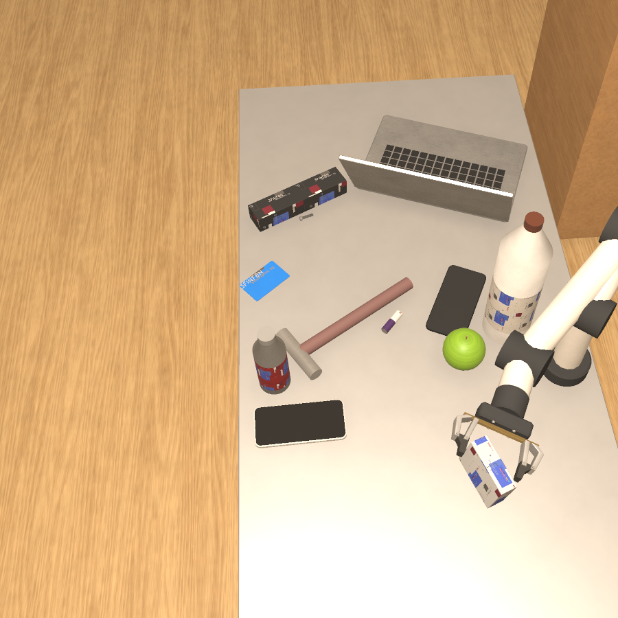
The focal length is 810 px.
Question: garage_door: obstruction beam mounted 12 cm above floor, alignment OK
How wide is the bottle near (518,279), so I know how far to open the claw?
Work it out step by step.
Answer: Depth: about 134.8 cm
Endpoints: (494, 270), (542, 285)
Size in pixels = sqrt((542 - 494)^2 + (285 - 270)^2) = 50 px
True size = depth * size in pixels / focal length = 134.8 * 50 / 810 = 8.3 cm
